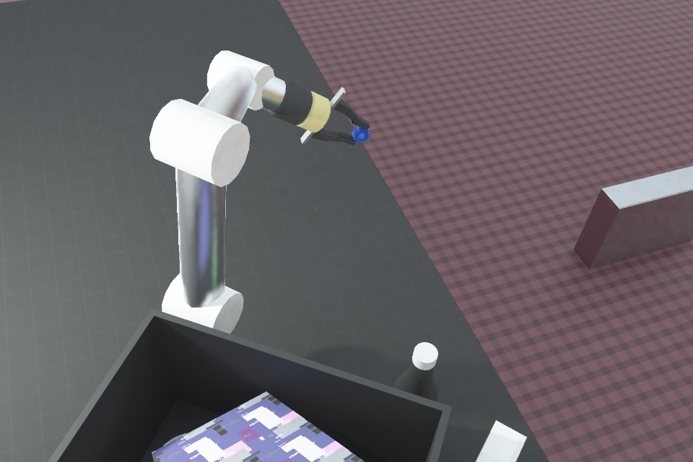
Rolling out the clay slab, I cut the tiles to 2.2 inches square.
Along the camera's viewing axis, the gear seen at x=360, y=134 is 50.4 inches out.
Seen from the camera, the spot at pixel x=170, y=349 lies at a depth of 36.1 inches.
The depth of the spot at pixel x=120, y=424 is 33.8 inches.
